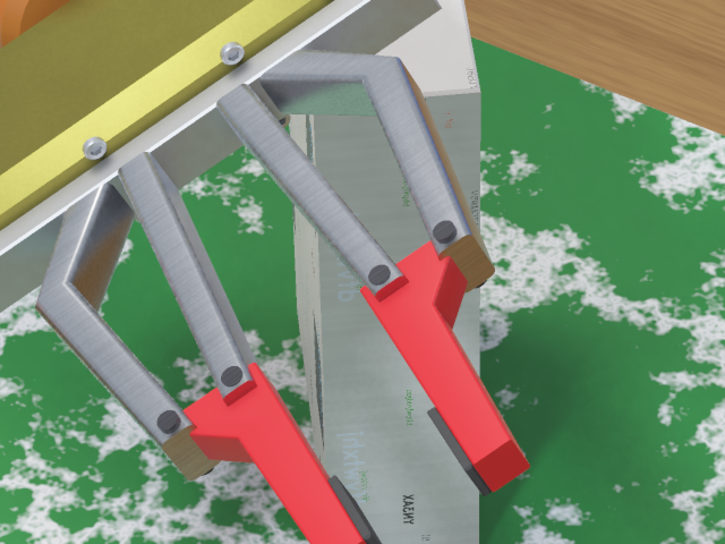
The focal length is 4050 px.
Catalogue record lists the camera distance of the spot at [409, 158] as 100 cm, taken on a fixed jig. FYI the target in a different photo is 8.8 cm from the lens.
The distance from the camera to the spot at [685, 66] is 261.3 cm.
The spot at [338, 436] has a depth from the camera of 129 cm.
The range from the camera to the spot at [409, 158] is 100 cm.
